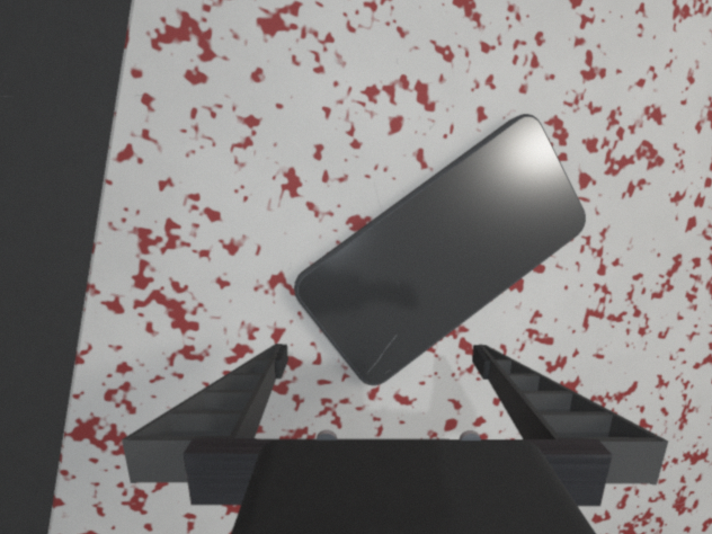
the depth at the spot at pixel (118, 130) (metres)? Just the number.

0.153

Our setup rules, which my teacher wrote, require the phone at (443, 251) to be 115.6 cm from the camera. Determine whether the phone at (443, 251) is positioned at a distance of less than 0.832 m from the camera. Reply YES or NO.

YES

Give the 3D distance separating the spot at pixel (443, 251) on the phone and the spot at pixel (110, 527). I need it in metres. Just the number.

0.223

